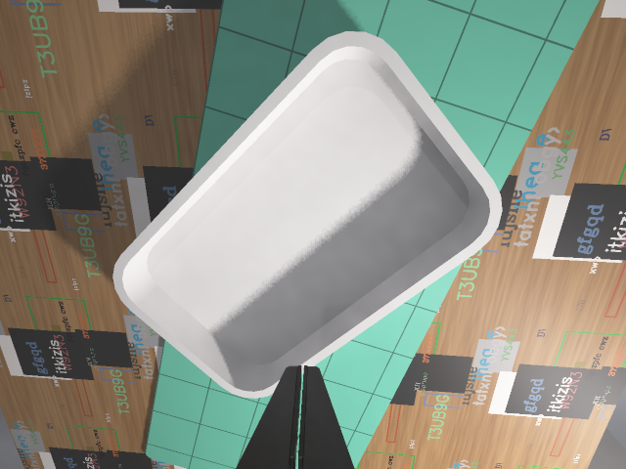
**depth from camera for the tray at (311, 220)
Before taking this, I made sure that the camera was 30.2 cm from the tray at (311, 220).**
Using the given value, 30.2 cm.

